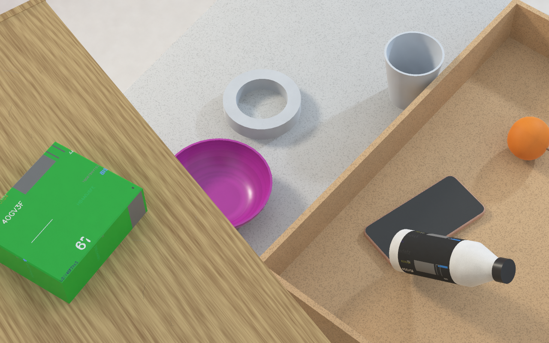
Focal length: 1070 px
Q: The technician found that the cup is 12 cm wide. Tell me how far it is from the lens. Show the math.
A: Actual span ≈ 12.0 cm (your figure)
Edges: (387, 84), (433, 37)
Apparent span = √((433 - 387)² + (84 - 37)²) = 66 px
Depth = focal length × actual span / apparent span = 1070 × 12.0 / 66 = 194.5 cm
